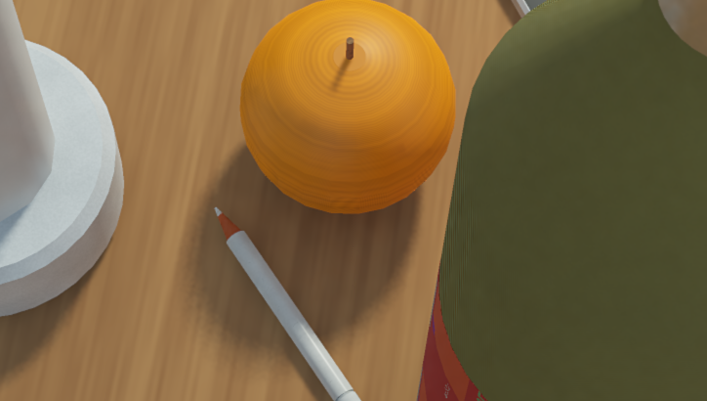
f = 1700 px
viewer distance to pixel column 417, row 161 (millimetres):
561
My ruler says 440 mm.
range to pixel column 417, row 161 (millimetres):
440
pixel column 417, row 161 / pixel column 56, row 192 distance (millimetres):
95
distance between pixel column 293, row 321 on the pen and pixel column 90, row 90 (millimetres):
83
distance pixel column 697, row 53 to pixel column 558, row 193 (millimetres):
37
